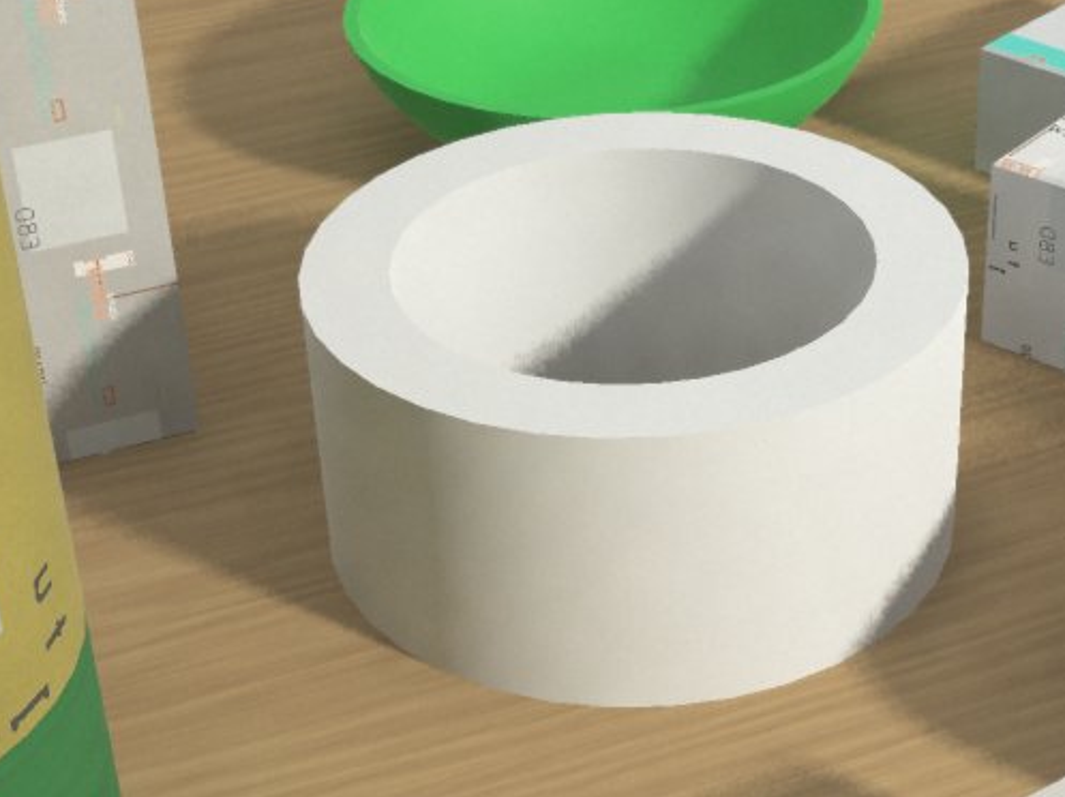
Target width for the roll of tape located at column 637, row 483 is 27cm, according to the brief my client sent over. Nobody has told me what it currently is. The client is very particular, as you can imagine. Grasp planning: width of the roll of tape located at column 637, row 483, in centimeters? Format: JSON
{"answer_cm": 9.8}
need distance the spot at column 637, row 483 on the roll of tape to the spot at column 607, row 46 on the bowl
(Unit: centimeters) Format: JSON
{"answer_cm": 23.2}
